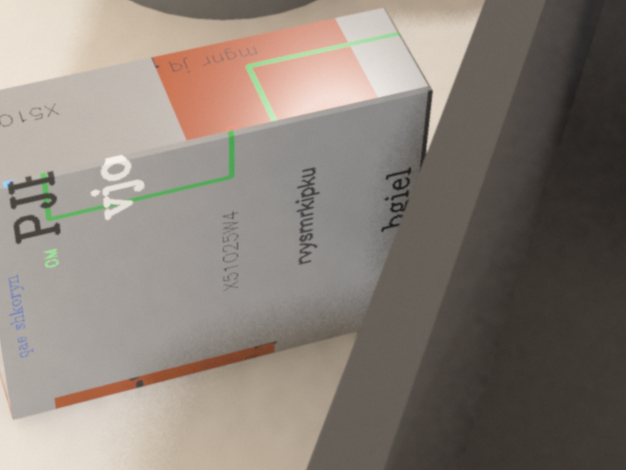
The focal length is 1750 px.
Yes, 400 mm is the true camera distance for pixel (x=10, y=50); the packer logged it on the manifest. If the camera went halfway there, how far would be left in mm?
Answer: 200
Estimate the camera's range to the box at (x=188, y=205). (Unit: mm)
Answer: 303
